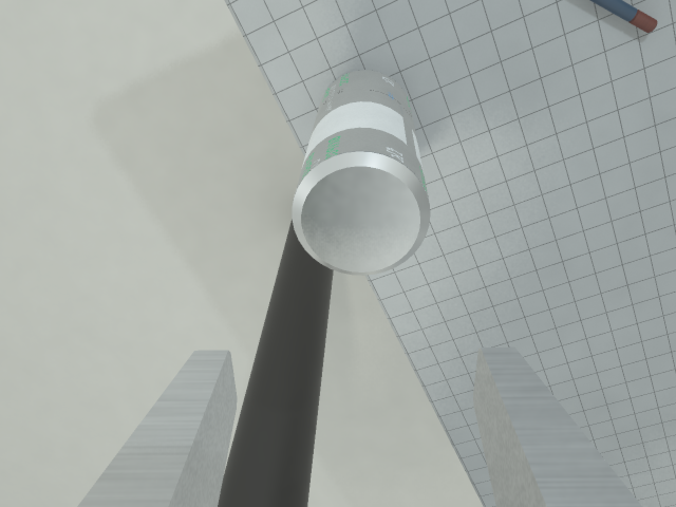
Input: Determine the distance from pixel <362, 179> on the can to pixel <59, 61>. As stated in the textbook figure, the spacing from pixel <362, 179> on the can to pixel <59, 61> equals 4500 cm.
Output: It looks closer to 92.8 cm, so I'd double-check that 4500 cm.
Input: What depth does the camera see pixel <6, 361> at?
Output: ~130.4 cm
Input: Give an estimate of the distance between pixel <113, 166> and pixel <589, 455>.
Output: ~106.8 cm
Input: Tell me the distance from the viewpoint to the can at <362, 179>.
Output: ~20.7 cm
